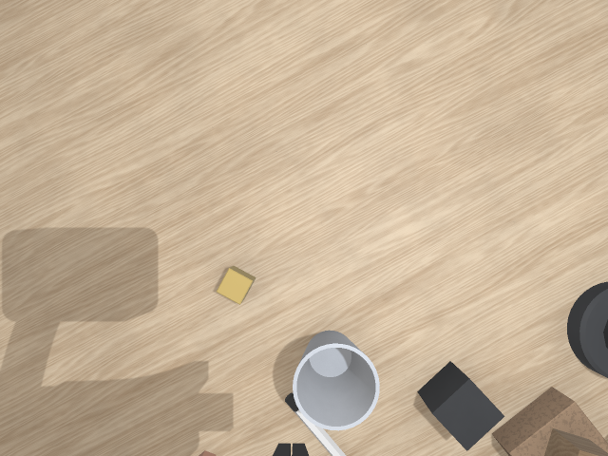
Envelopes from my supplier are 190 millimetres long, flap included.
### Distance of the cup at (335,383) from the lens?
~351 millimetres.

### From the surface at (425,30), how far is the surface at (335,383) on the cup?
~340 millimetres.

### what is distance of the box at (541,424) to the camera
~337 millimetres.

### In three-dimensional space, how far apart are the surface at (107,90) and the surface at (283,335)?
~287 millimetres.

